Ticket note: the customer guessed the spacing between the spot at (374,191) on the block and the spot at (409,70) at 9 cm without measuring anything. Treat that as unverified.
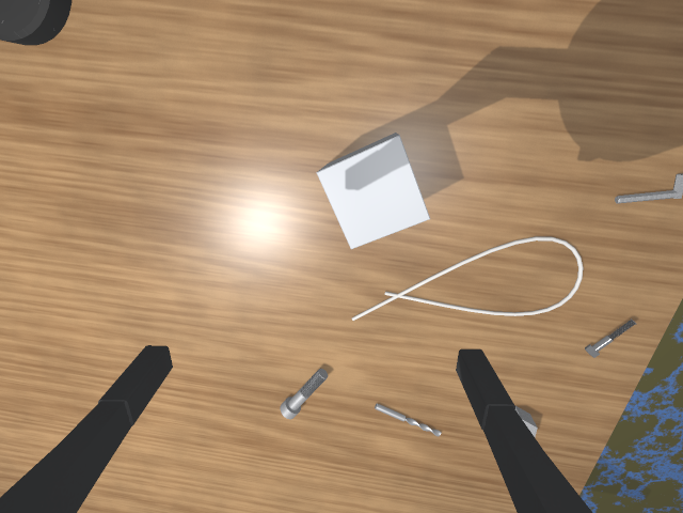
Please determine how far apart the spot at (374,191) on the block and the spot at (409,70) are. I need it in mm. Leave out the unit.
96
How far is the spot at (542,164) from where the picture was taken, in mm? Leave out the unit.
256
